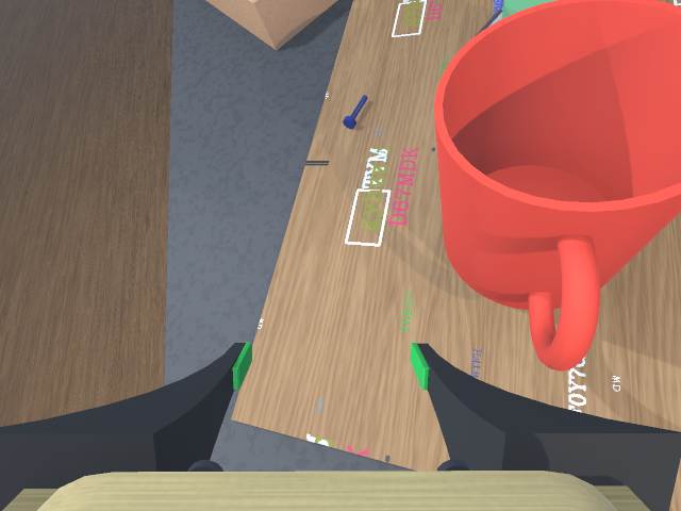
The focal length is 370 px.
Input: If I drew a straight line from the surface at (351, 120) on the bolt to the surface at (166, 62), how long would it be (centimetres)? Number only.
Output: 201.2
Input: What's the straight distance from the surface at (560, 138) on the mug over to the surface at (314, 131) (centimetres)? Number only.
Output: 16.8
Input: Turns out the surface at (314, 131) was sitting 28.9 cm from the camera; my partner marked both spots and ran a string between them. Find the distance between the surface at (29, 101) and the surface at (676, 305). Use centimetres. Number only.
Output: 283.4
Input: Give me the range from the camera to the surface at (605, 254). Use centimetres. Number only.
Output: 13
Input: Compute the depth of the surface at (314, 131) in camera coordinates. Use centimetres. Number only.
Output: 28.9
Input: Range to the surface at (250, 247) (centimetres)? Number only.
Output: 26.1
